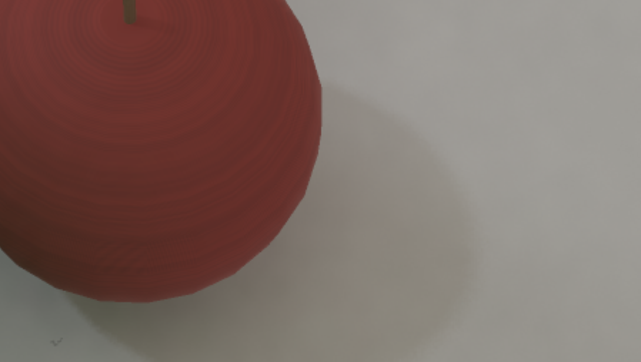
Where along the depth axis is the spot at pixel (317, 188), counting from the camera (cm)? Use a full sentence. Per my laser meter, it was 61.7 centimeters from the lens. The scene depth at the spot at pixel (317, 188) is 61.7 centimeters.
